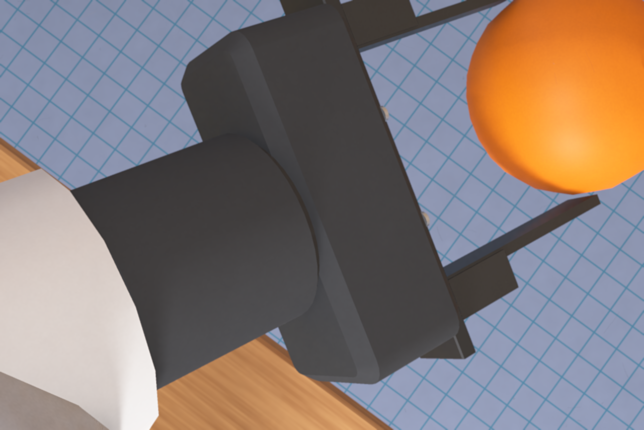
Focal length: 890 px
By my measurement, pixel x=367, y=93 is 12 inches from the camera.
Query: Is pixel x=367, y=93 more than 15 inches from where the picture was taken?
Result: No
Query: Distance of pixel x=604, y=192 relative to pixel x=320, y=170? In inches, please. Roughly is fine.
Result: Straight line: 57 inches.
